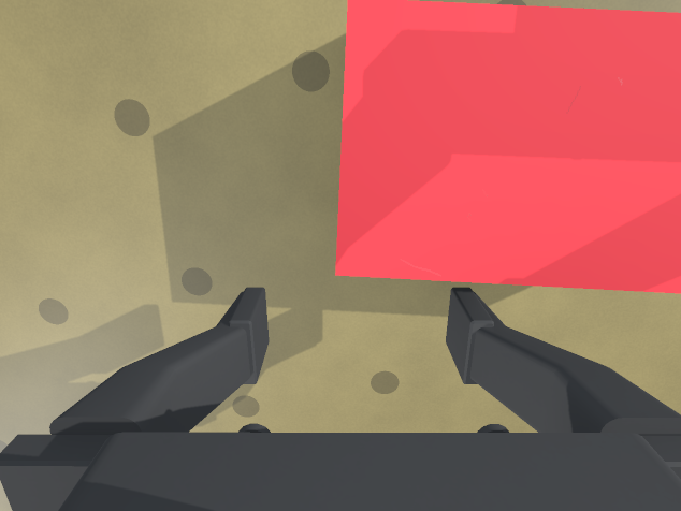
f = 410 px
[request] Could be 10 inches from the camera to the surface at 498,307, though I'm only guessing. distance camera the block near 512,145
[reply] About 3.4 inches.
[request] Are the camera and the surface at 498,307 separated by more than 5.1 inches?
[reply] Yes
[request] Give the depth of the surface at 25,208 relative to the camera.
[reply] Close to 5.6 inches.
